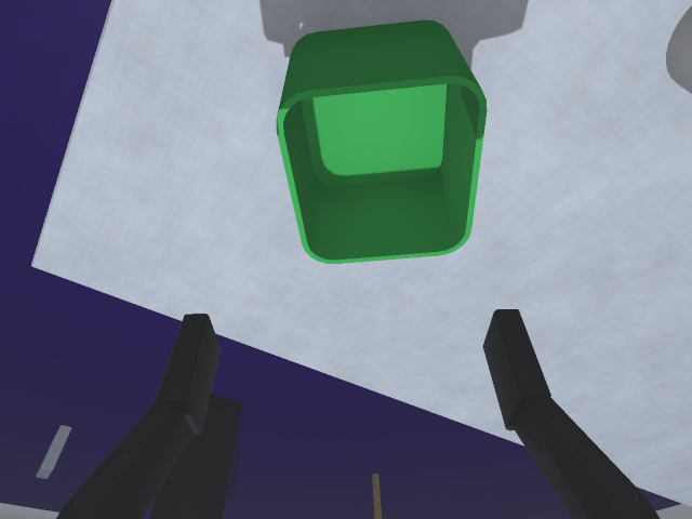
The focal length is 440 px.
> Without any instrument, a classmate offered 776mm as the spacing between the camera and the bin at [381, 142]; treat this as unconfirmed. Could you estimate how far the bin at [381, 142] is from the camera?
325mm.
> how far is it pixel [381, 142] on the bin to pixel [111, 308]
1843mm.
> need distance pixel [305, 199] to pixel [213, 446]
2205mm.
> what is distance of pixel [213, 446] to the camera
2170mm.
